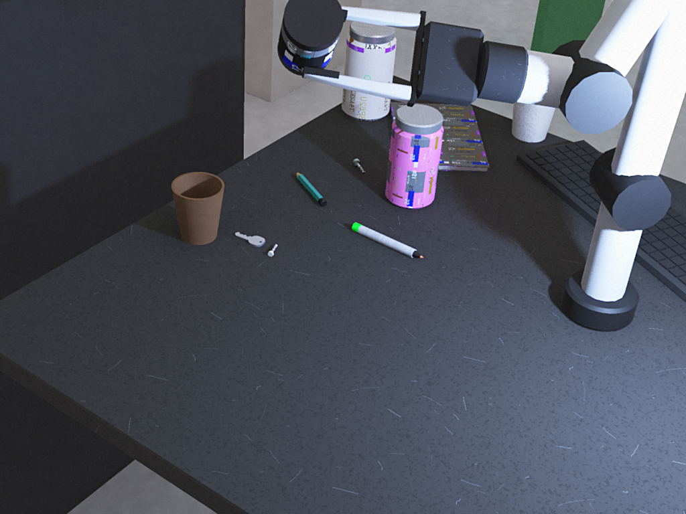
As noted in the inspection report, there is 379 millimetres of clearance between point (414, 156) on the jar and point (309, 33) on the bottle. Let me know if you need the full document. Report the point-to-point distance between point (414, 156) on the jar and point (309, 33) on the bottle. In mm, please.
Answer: 379 millimetres.
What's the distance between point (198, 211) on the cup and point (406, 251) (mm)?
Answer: 220 millimetres.
